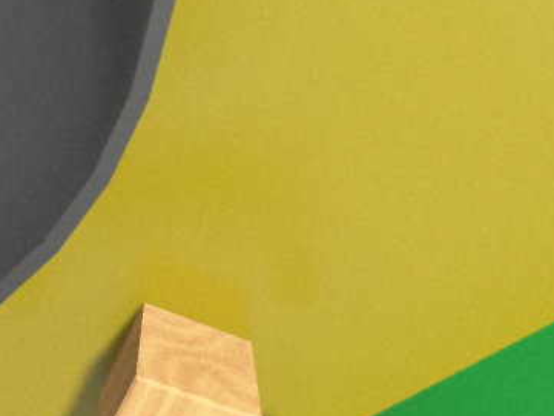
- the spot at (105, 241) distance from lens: 0.164 metres
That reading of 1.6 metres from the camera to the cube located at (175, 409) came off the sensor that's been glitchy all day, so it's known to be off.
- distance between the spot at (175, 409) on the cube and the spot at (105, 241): 0.044 metres
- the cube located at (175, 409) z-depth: 0.15 metres
